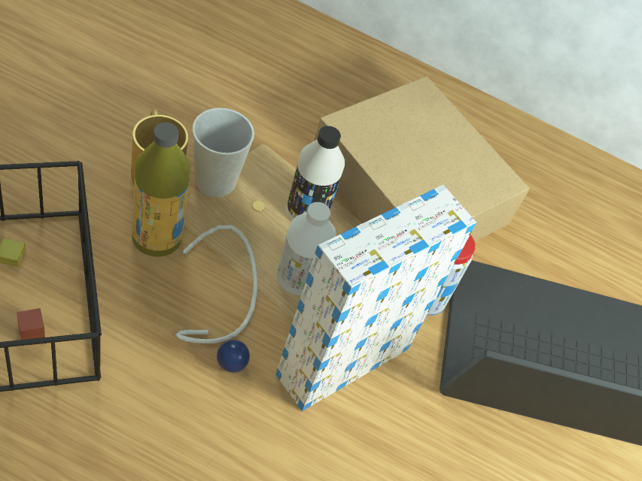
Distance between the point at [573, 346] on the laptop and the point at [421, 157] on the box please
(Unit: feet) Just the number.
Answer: 1.2
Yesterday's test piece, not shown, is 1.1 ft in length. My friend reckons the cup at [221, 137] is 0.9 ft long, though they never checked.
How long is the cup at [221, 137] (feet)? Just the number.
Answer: 0.4
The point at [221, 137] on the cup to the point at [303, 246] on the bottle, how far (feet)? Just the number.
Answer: 0.8
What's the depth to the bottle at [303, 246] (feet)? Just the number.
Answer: 4.1
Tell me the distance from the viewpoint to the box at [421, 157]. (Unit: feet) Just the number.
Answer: 4.6
